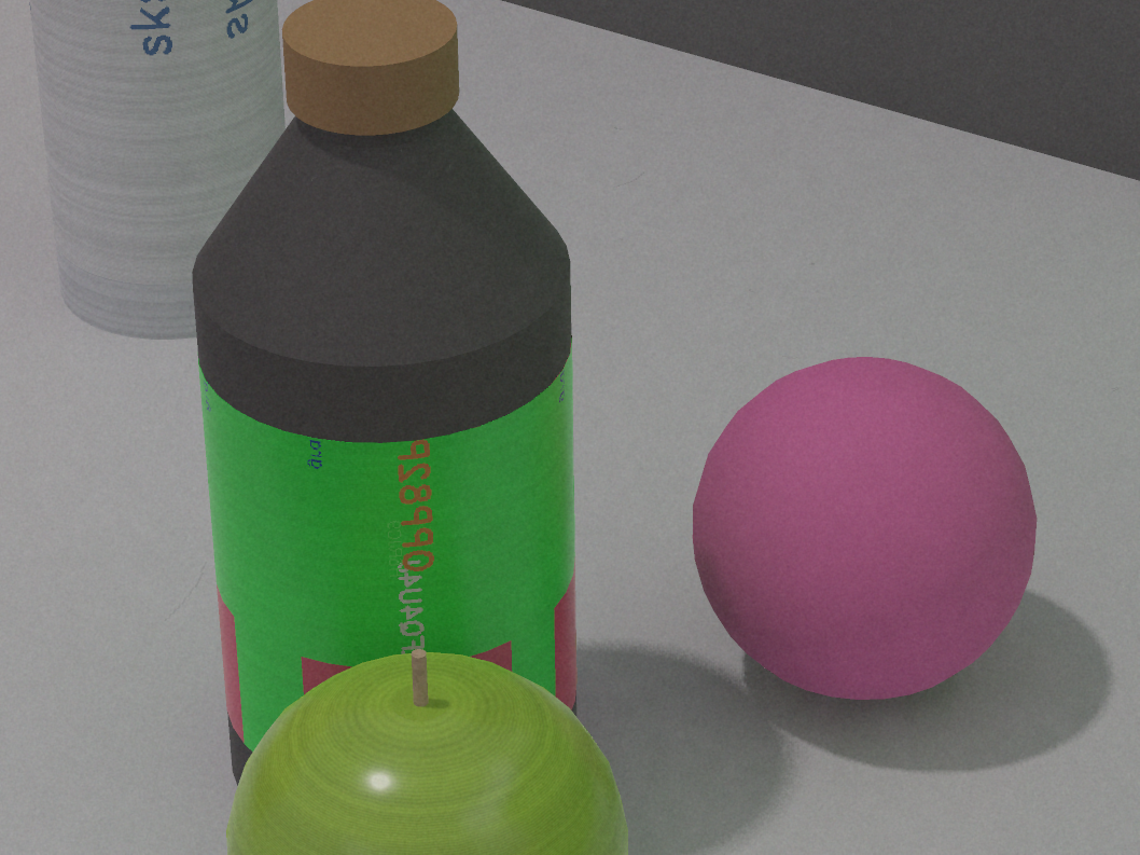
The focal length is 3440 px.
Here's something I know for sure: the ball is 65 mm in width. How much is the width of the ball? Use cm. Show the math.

True size = 6.5 cm, as given
So the width is 6.5 cm.
